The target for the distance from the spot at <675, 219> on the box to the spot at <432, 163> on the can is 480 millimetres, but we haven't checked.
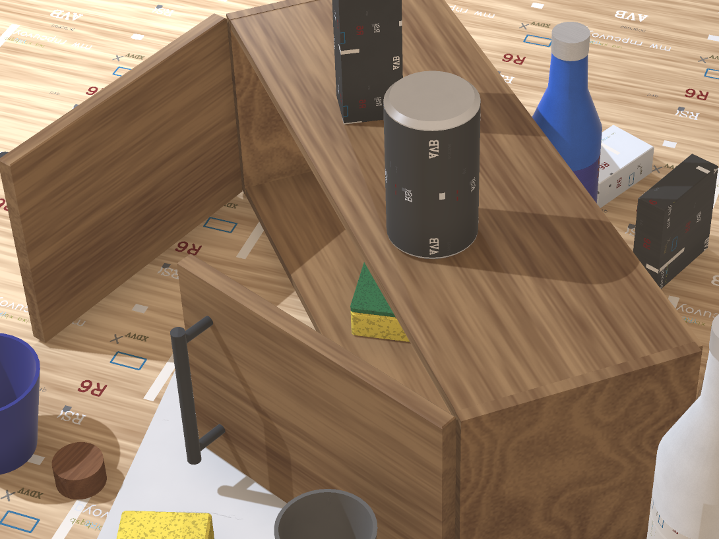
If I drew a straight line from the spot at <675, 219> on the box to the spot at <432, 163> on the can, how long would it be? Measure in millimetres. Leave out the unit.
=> 349
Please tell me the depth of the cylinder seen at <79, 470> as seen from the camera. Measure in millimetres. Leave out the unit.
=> 1383
